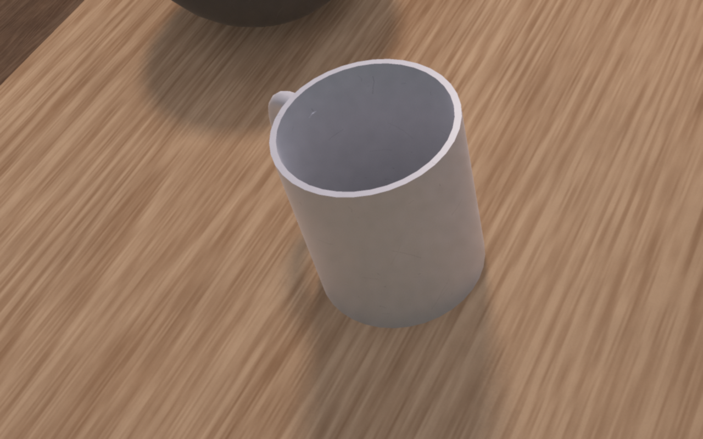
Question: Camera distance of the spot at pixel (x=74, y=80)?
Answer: 0.627 meters

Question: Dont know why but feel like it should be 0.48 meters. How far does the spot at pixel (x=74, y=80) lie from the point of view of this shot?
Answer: 0.627 meters

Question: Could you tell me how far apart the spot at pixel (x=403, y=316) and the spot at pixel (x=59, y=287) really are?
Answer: 0.197 meters

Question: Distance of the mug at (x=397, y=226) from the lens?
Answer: 0.387 meters

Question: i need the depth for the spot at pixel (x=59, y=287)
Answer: 0.506 meters

